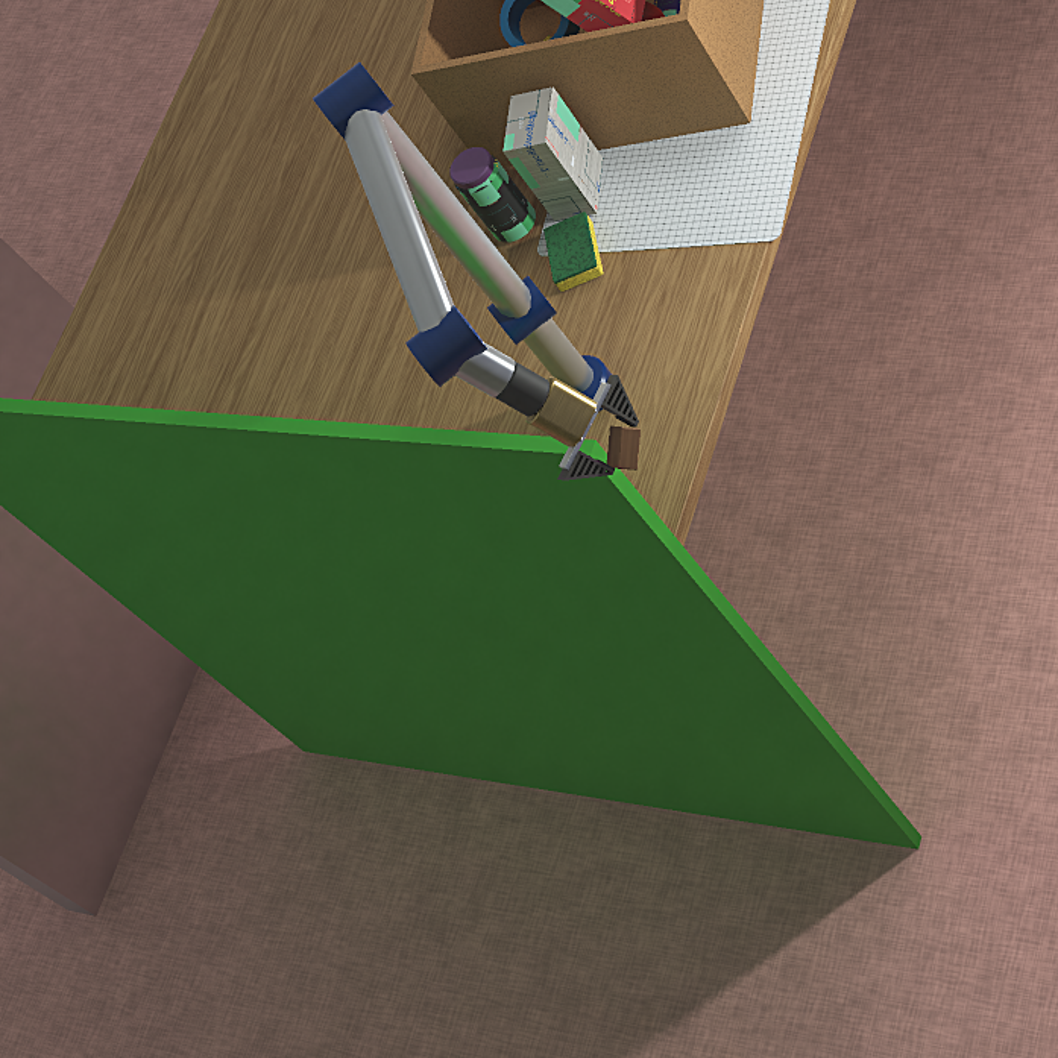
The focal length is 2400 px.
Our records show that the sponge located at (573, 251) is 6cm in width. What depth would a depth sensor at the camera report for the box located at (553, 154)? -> 272cm
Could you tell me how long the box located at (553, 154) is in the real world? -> 17cm
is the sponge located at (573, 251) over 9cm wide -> no
